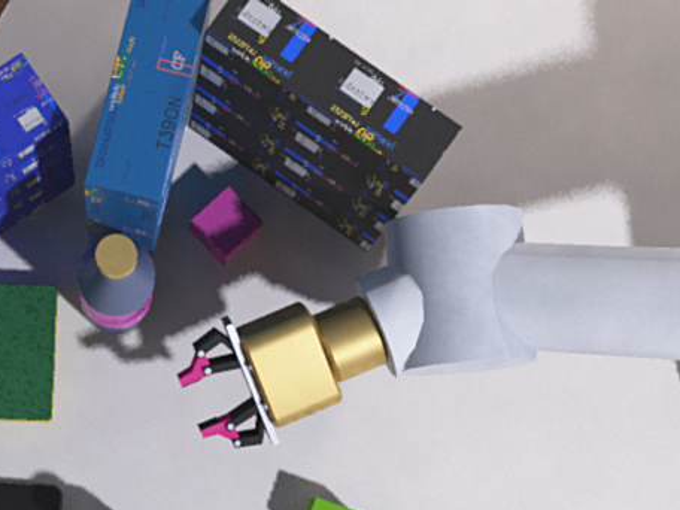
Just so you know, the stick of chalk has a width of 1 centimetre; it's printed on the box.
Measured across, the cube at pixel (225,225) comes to 5 centimetres.
